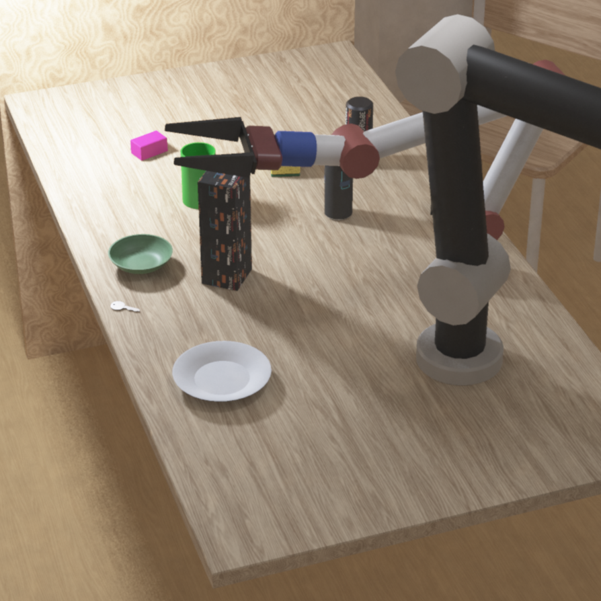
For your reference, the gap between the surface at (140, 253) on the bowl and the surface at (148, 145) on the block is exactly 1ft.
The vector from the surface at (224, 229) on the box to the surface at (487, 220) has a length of 1.3ft.
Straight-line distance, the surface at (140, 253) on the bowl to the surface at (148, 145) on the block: 1ft.
